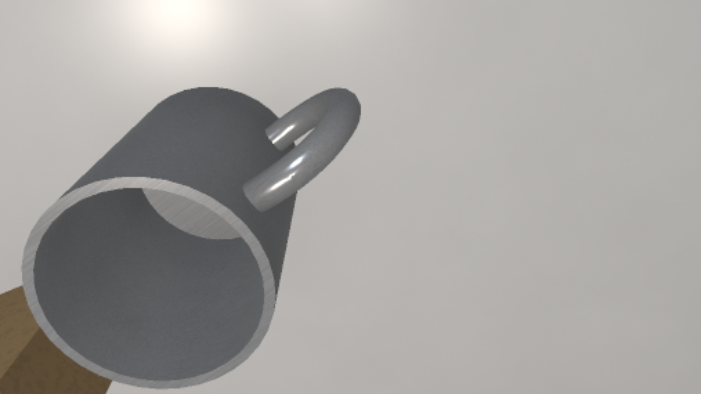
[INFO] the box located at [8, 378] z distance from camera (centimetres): 20.2
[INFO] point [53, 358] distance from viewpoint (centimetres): 22.4
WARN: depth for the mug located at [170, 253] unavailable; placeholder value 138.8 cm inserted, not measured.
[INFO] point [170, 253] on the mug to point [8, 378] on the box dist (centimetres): 6.7
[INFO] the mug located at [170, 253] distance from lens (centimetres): 24.3
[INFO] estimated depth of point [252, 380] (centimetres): 29.8
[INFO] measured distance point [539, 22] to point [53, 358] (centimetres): 21.4
